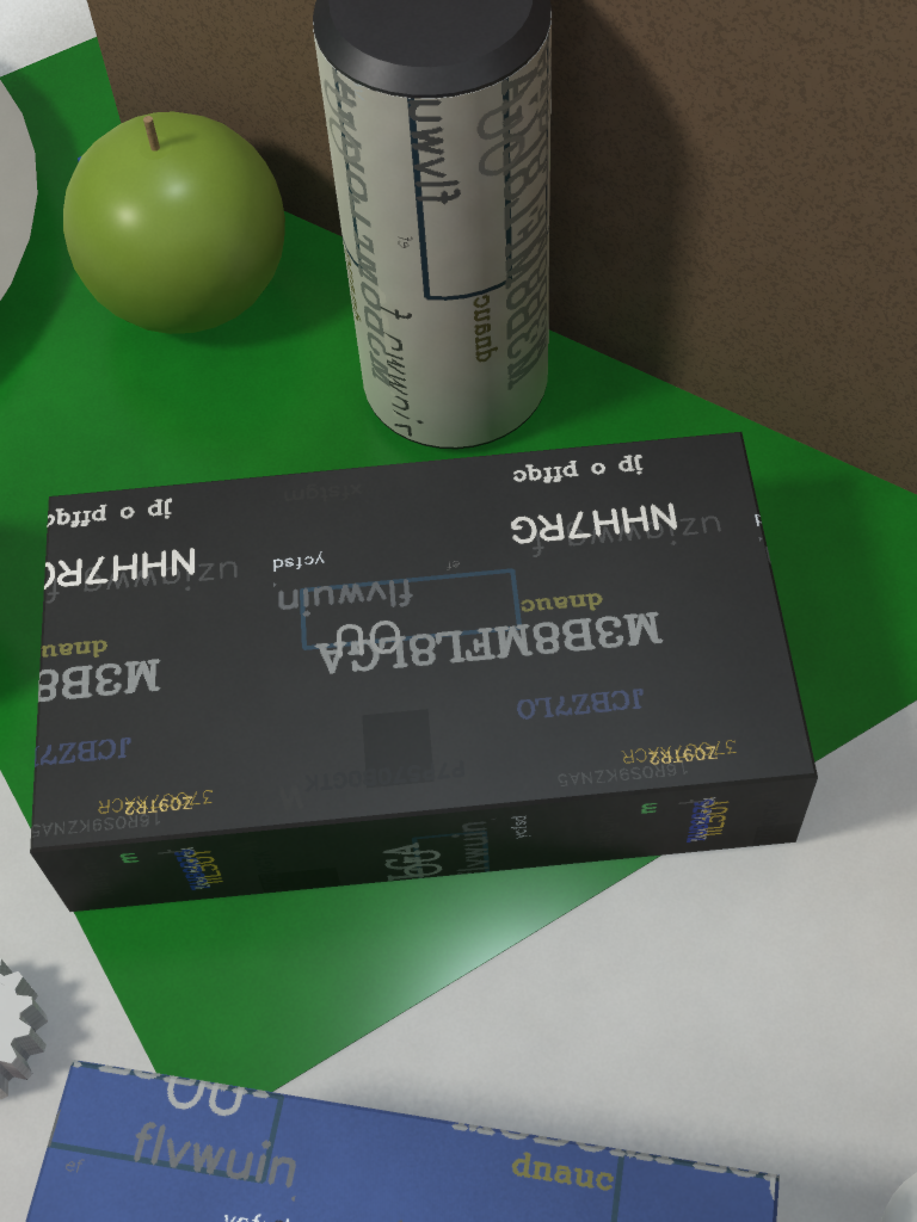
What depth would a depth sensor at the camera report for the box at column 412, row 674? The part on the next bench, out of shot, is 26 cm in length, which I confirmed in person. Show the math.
Actual size ≈ 17.5 cm
Opposite edges: (39, 706), (786, 634)
Apparent size = sqrt((786 - 39)^2 + (706 - 634)^2) = 750 px
Focal length ≈ 1640 px
Distance = focal length * actual size / apparent size = 1640 * 17.5 / 750 = 38.3 cm
